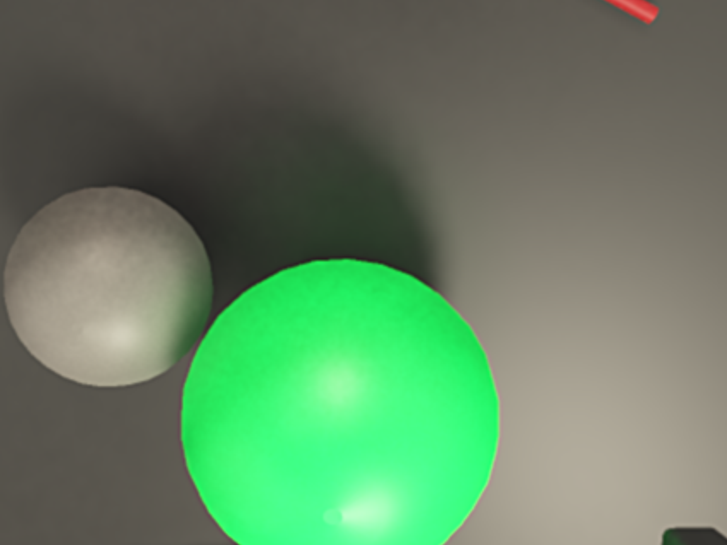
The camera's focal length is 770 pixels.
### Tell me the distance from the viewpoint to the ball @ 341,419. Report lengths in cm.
13.1 cm.

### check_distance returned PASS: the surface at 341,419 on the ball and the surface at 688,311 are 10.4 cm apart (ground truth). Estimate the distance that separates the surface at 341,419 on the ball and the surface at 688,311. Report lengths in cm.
10.4 cm.

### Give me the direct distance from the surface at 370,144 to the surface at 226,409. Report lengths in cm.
7.1 cm.

